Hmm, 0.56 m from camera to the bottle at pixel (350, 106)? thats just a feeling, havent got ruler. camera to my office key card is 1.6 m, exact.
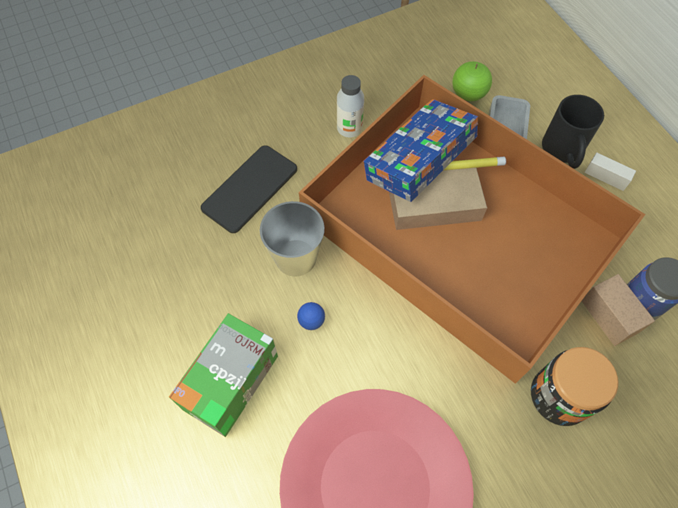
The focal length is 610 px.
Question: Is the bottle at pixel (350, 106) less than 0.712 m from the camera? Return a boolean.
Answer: False

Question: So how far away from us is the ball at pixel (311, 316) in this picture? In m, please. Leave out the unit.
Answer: 0.837

